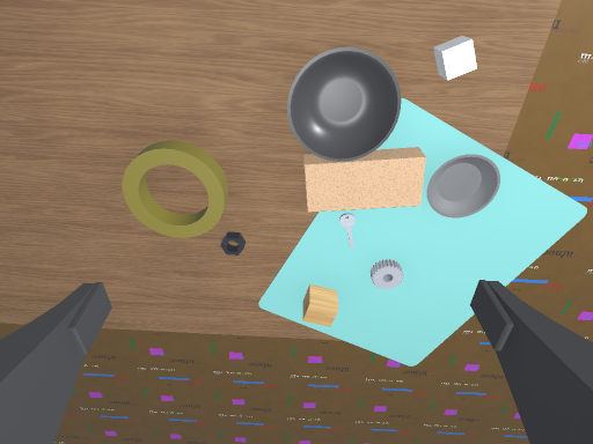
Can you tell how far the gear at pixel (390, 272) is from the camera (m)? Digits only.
0.471
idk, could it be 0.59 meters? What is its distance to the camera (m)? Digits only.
0.471
